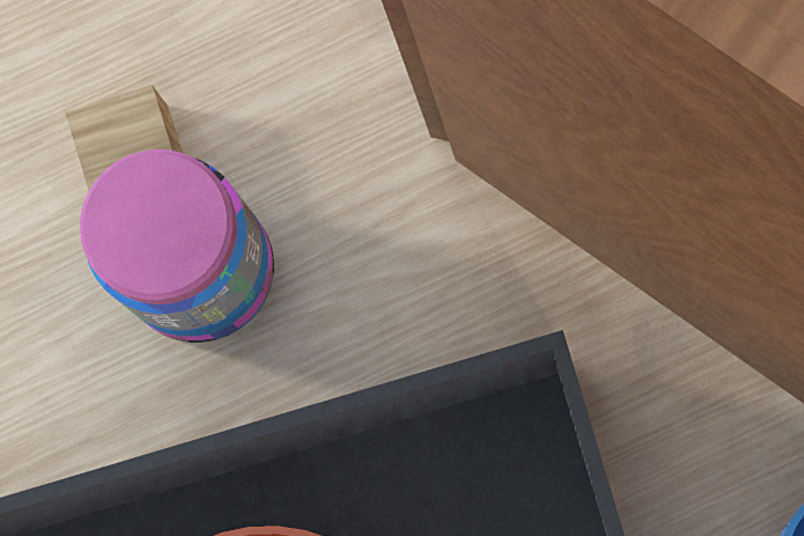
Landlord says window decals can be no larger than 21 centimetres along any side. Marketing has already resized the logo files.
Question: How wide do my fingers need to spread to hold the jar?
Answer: About 6.1 centimetres

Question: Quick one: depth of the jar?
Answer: About 99 centimetres

